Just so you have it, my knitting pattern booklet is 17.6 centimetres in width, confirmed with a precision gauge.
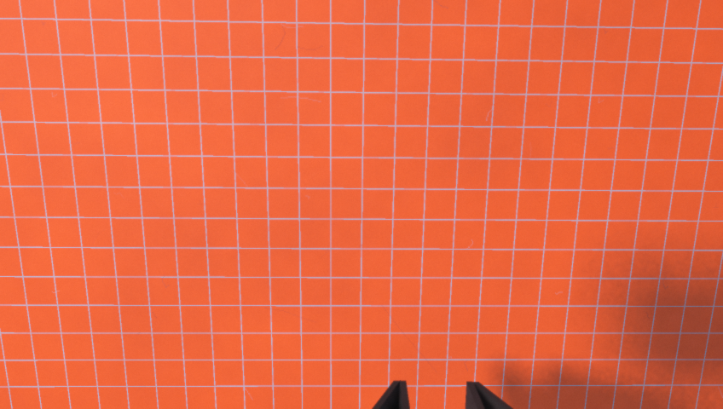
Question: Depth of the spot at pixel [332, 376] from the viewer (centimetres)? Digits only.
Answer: 24.2

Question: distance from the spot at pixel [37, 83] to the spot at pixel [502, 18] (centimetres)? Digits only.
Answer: 17.7

